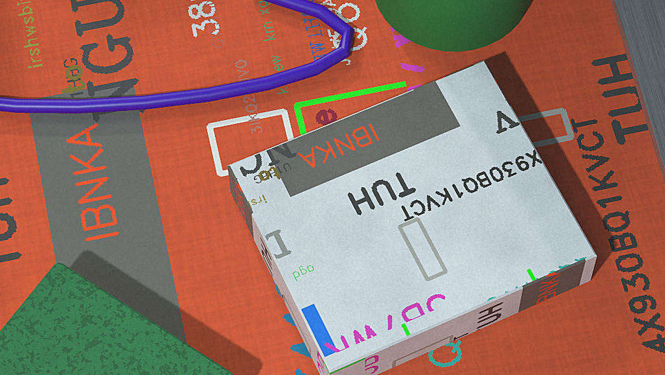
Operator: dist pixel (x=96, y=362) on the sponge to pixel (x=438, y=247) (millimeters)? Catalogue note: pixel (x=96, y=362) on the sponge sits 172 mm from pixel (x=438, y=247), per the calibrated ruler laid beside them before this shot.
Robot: 172 mm
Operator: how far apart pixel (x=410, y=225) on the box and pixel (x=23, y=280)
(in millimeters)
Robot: 194 mm
